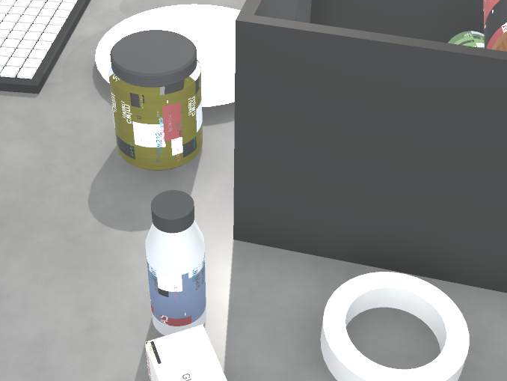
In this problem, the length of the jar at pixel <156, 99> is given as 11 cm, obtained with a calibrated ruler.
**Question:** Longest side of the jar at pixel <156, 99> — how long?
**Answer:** 11 cm

